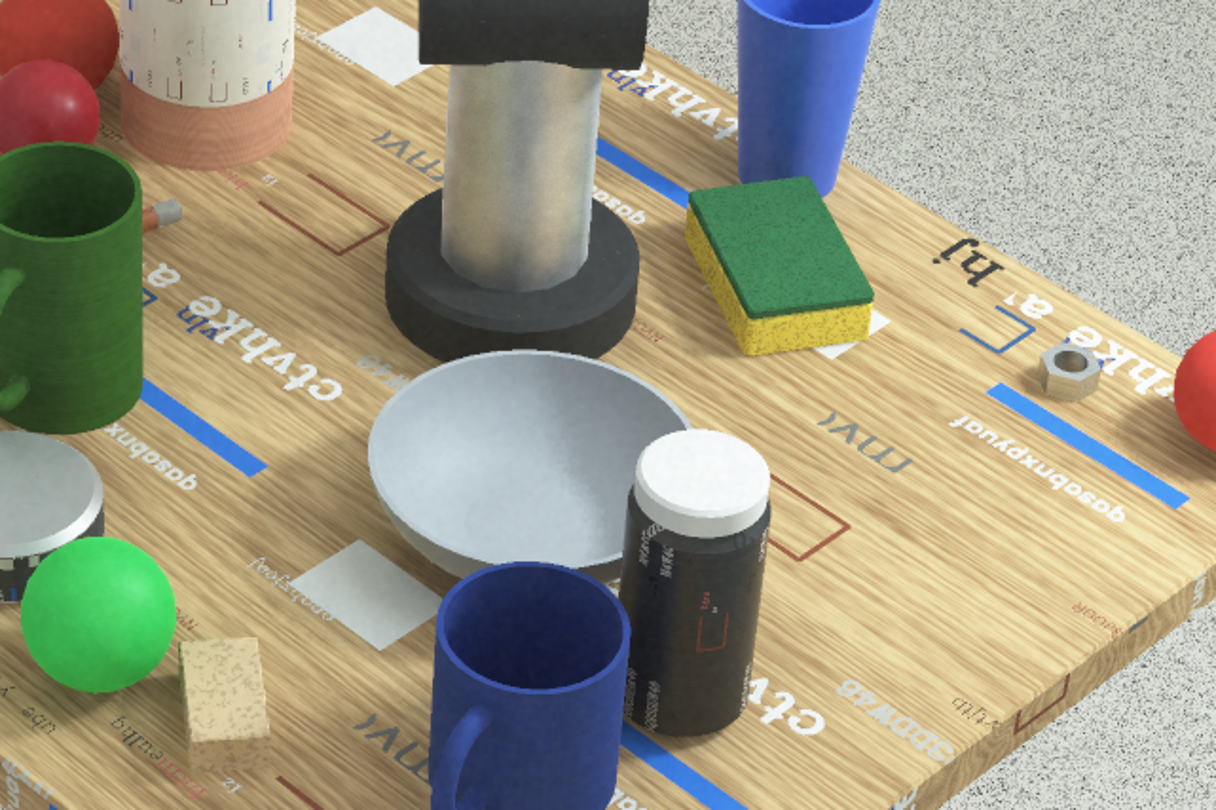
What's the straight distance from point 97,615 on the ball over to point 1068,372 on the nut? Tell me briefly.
From point 97,615 on the ball to point 1068,372 on the nut it is 0.5 metres.
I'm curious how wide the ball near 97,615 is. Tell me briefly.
The width of the ball near 97,615 is 0.07 metres.
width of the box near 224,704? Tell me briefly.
In reality, the box near 224,704 is 0.03 metres wide.
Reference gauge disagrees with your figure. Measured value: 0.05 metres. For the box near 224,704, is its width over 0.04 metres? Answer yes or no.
Yes
